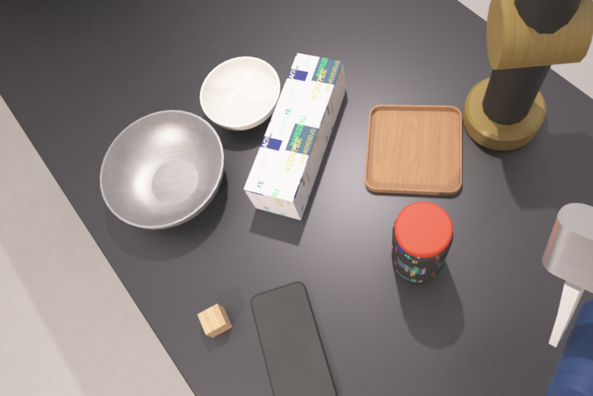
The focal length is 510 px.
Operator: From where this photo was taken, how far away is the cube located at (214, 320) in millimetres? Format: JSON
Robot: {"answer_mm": 652}
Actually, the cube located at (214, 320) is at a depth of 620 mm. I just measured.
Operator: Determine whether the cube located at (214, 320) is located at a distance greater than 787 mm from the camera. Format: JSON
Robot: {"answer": false}
